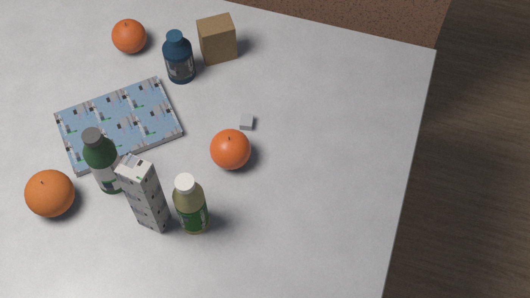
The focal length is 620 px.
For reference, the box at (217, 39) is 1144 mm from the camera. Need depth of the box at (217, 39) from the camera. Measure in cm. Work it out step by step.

Distance = 114.4 cm (your figure)
No estimate is needed, so the answer is 114.4 cm.
